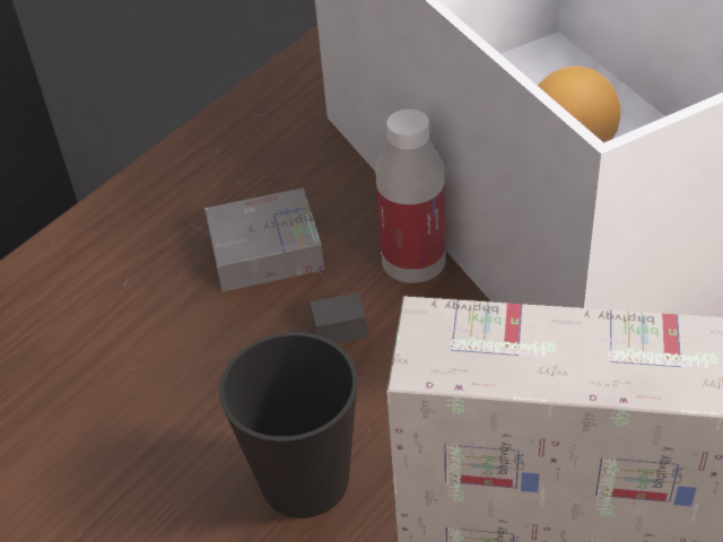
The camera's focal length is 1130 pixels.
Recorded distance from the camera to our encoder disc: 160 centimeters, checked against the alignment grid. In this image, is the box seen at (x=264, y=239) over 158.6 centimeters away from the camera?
No

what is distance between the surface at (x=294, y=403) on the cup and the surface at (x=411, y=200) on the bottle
17.7 centimeters

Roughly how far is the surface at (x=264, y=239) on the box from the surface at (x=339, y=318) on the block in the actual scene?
10.1 centimeters

